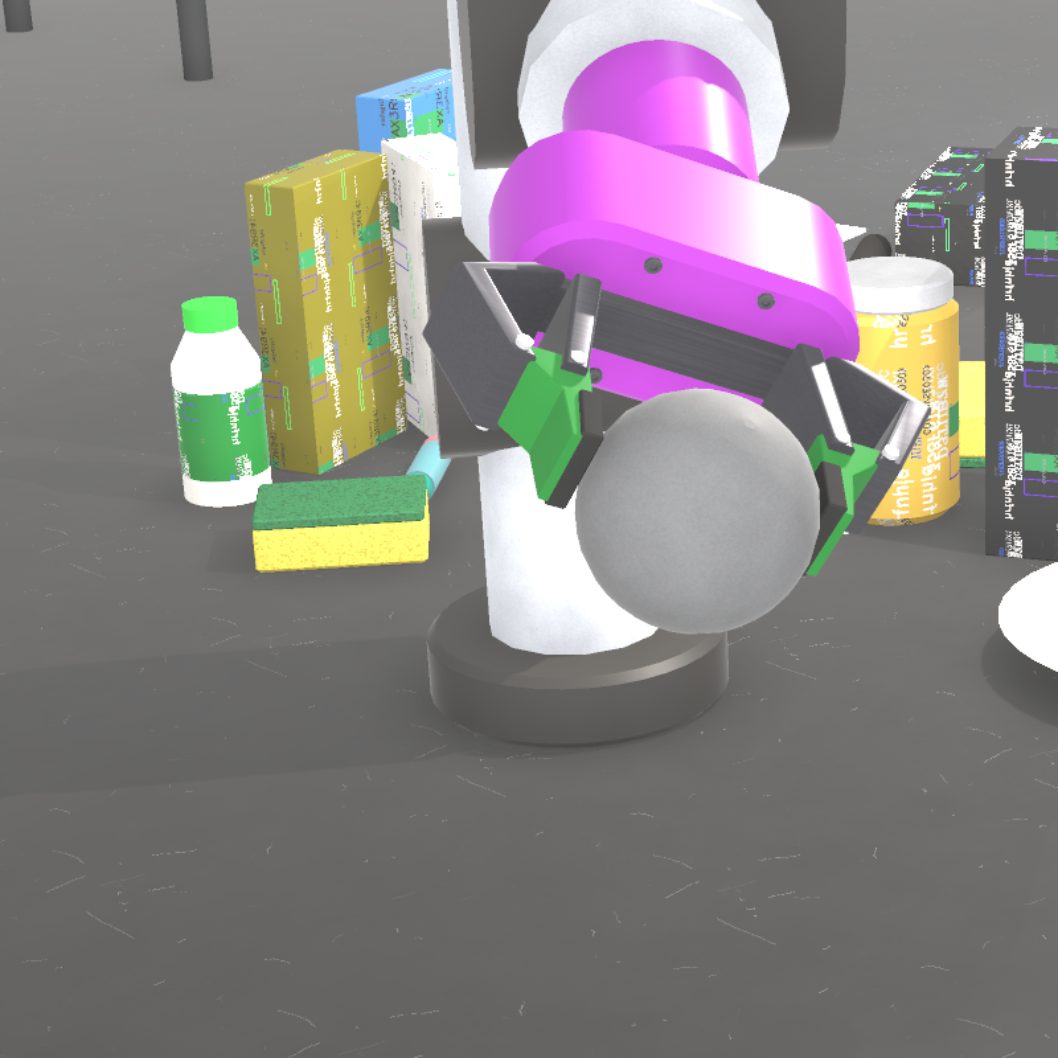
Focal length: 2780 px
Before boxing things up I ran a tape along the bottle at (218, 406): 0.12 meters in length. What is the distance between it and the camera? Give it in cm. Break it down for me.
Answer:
True size ≈ 12.0 cm (given)
Endpoints: (208, 296), (230, 505)
Size in the image = √((230 - 208)² + (505 - 296)²) = 210 px
Distance = focal length × true size / size in the image = 2780 × 12.0 / 210 = 158.9 cm
